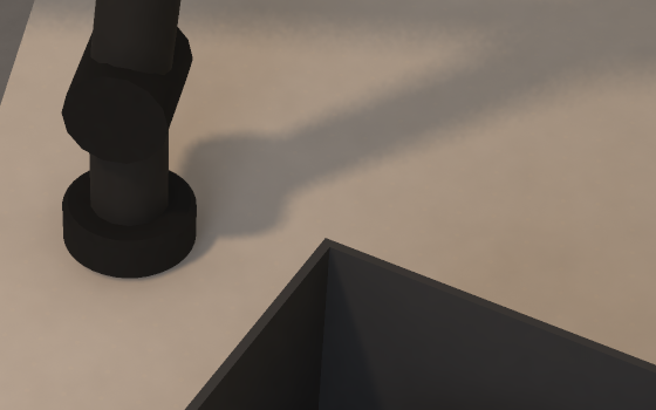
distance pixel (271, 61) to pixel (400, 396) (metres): 0.4
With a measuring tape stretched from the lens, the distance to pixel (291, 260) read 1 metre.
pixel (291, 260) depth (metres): 1
